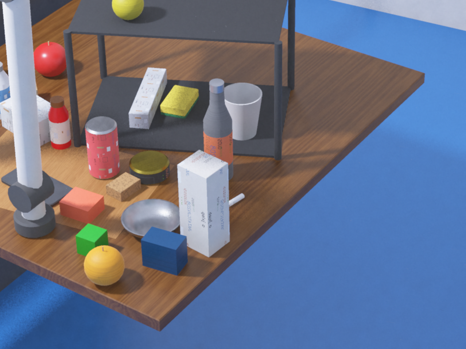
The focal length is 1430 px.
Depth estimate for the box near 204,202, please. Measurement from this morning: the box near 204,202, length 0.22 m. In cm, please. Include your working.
Actual size = 22.0 cm (given)
Endpoints: (202, 151), (206, 255)
Size in pixels = sqrt((206 - 202)^2 + (255 - 151)^2) = 104 px
Distance from the camera = focal length * actual size / size in pixels = 1430 * 22.0 / 104 = 302.5 cm
